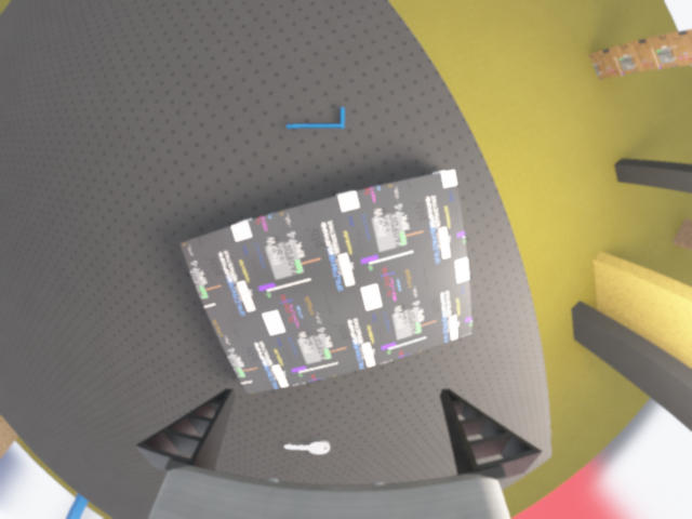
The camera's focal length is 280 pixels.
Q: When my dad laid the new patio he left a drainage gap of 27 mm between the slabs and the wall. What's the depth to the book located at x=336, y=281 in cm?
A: 19.9 cm
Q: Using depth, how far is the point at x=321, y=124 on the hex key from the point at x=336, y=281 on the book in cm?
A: 11.1 cm
